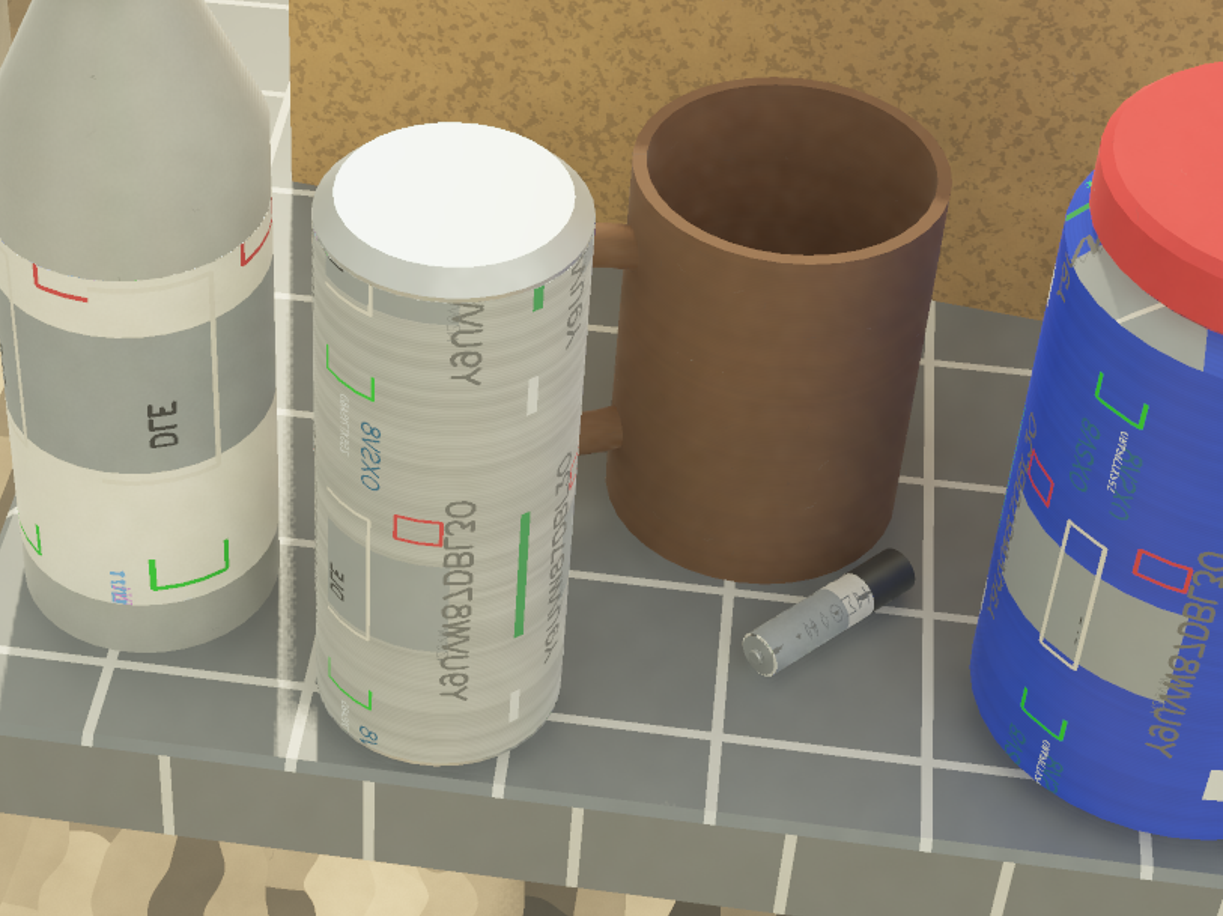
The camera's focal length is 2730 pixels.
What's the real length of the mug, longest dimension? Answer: 11.3 centimeters
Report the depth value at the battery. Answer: 59.8 centimeters
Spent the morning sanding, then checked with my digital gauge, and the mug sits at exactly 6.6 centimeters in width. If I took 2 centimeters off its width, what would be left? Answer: 4.6 centimeters
